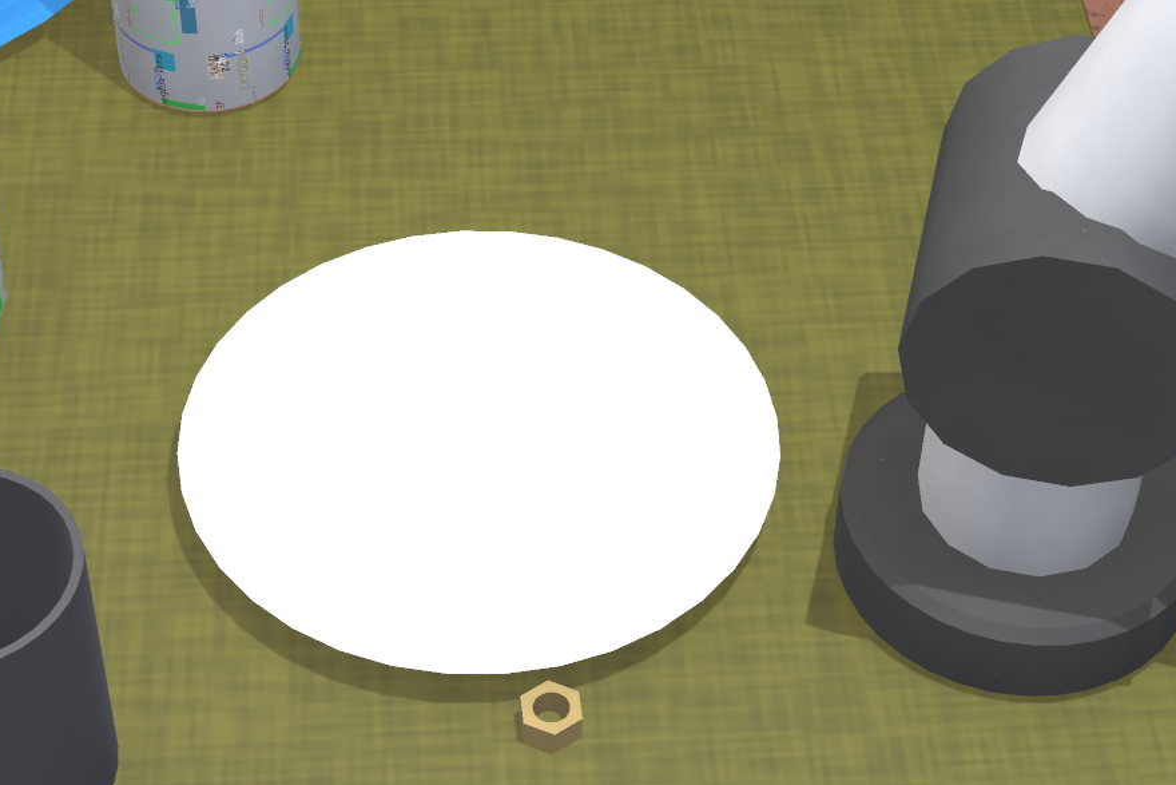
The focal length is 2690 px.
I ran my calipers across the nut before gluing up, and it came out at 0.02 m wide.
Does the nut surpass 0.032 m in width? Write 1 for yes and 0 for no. 0
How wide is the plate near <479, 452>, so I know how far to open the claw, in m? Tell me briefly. 0.211 m wide.
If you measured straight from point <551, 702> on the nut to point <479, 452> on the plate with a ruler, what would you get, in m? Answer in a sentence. It comes to 0.115 m.
